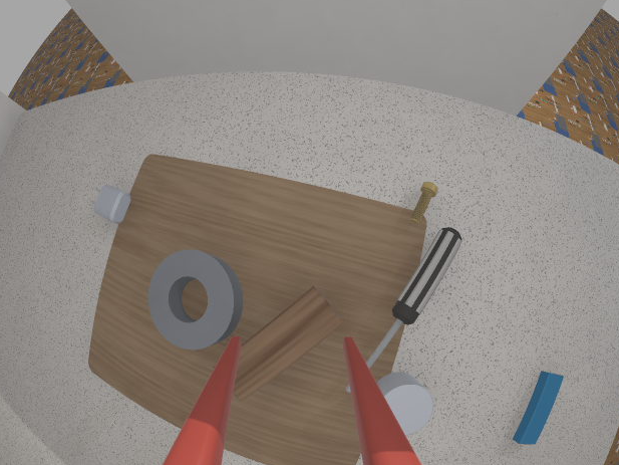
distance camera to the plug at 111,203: 20 cm
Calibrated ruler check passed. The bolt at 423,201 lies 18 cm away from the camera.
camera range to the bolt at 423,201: 18 cm
